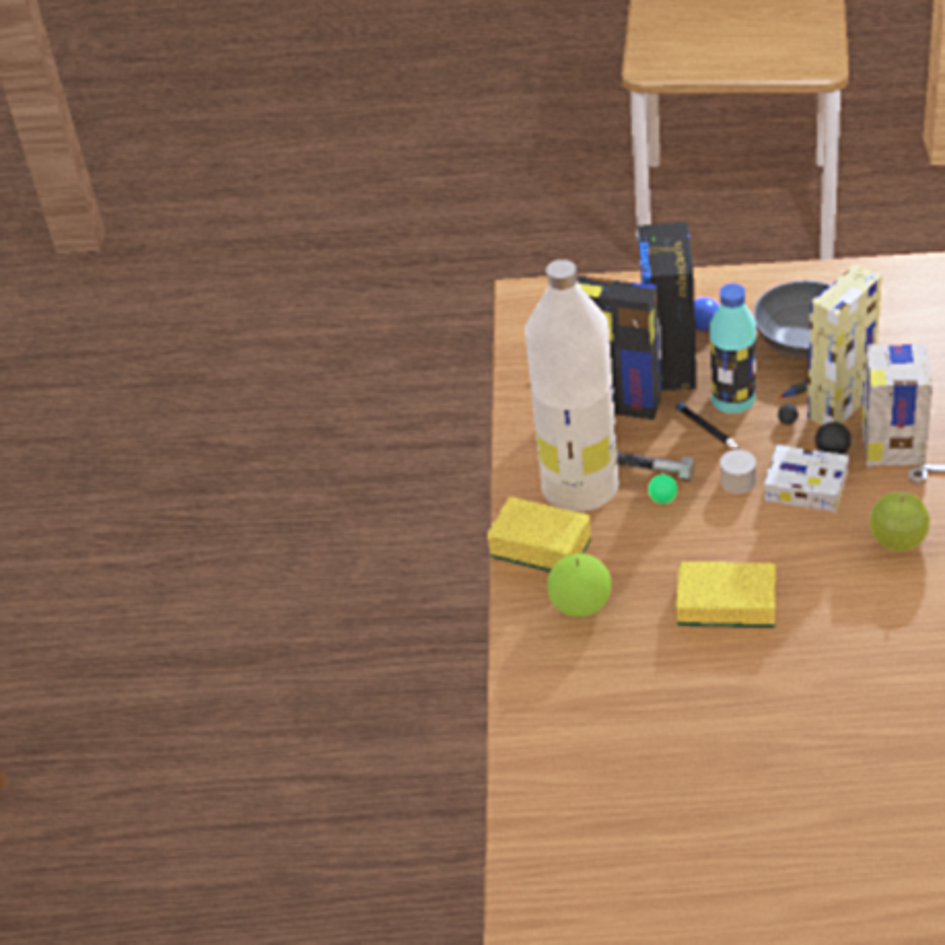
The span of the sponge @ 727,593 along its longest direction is 0.1 meters.
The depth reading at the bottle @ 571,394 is 2 meters.
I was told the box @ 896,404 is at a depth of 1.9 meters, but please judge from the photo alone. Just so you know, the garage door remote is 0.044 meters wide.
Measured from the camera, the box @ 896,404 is 2 meters away.
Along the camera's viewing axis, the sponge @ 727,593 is 1.9 meters out.
